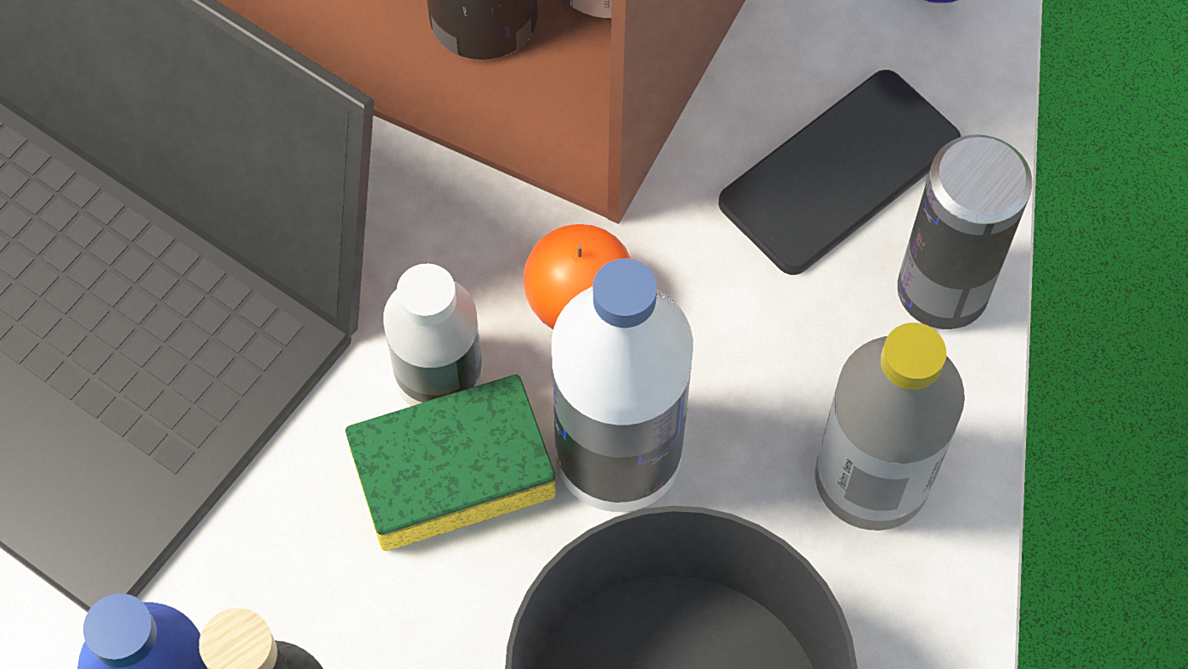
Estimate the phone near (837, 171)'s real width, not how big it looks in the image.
6.9 centimetres

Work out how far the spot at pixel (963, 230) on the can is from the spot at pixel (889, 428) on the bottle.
12.2 centimetres

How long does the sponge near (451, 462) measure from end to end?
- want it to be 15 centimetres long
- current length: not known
9.9 centimetres

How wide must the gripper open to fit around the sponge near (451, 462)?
7 centimetres

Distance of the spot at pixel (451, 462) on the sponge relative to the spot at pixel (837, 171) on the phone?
29.5 centimetres

